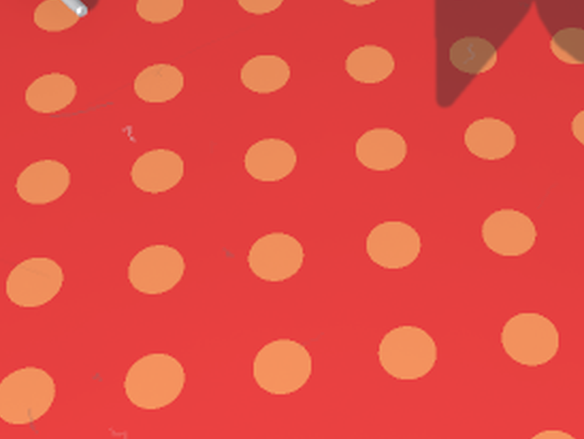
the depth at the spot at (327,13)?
305 millimetres.
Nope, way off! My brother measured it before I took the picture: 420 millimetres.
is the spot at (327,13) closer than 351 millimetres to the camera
No.
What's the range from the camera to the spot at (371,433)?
317 millimetres.
